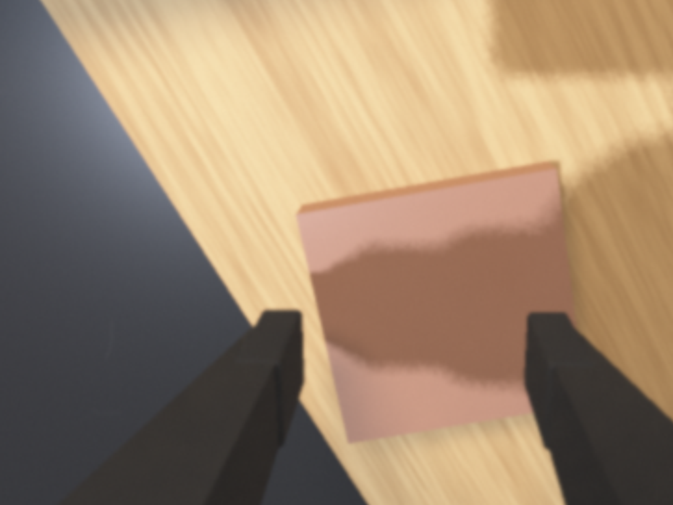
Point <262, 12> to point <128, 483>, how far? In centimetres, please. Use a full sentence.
The direct distance between point <262, 12> and point <128, 483> works out to 9.7 centimetres.
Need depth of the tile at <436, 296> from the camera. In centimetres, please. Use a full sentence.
The distance between the lens and the tile at <436, 296> is 14.4 centimetres.
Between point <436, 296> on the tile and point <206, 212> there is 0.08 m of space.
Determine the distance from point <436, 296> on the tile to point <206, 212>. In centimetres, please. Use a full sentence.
The Euclidean distance from point <436, 296> on the tile to point <206, 212> measures 8 centimetres.
